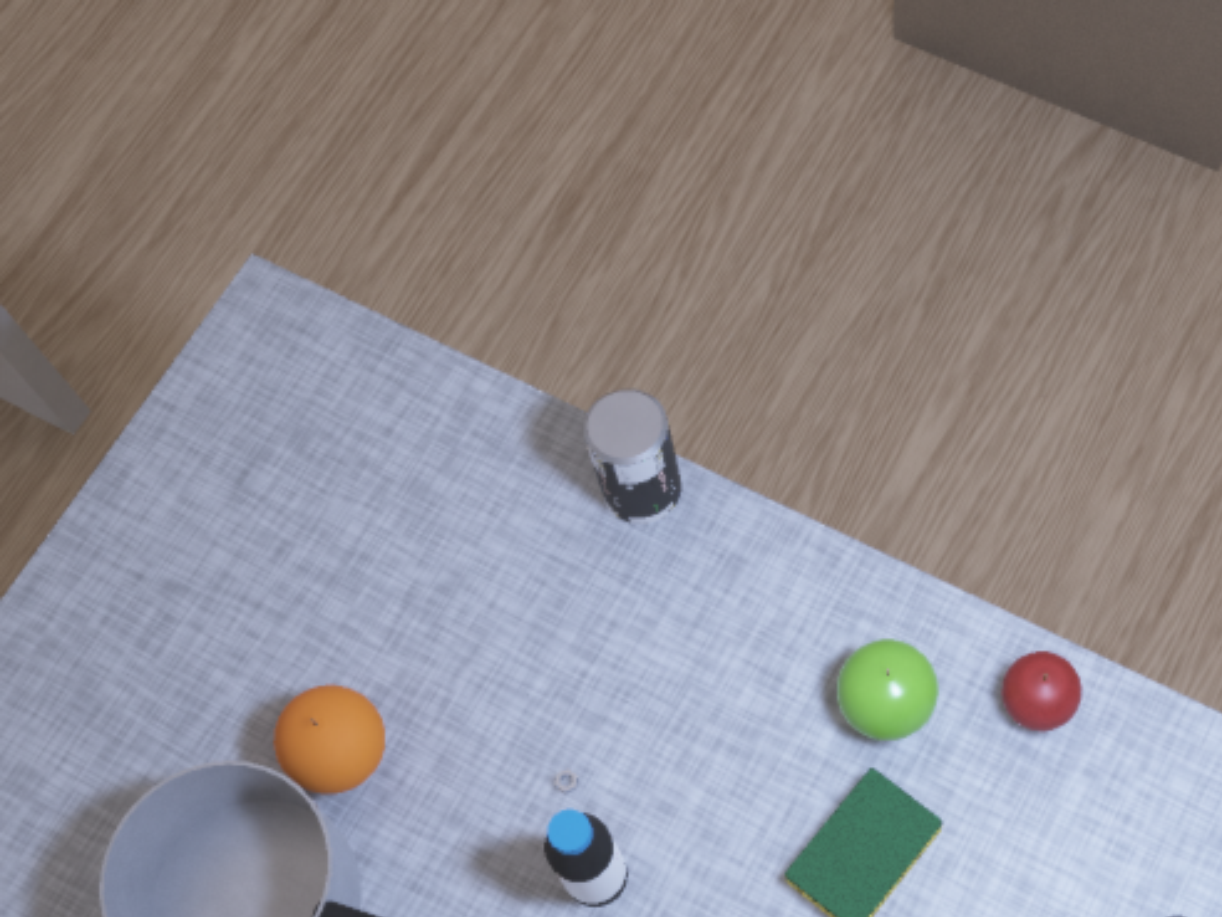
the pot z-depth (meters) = 1.45
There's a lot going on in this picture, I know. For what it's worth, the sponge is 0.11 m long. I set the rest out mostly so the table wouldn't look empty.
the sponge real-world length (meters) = 0.11
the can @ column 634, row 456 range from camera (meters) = 1.47
